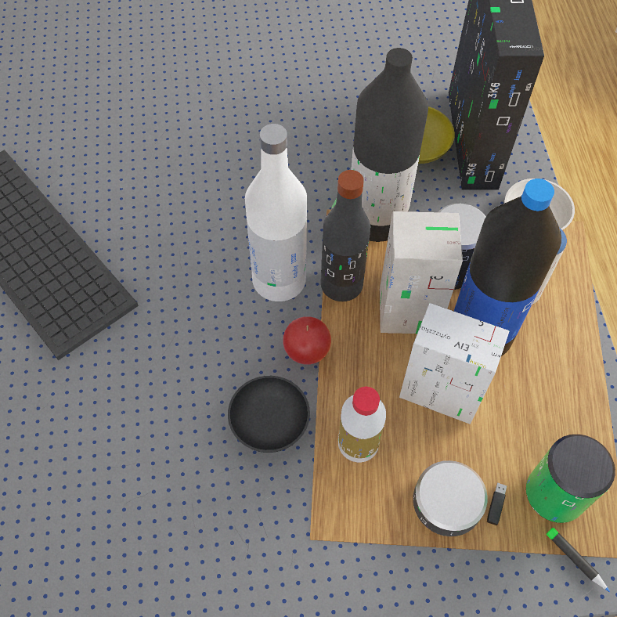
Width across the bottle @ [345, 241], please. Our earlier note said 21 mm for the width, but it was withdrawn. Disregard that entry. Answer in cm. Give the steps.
Distance ≈ 102.1 cm
Opposite edges: (322, 234), (368, 236)
Size in the image = √((368 − 322)² + (236 − 234)²) = 46 px
Focal length ≈ 820 px
Physical size = distance × size in the image / focal length = 102.1 × 46 / 820 = 5.7 cm
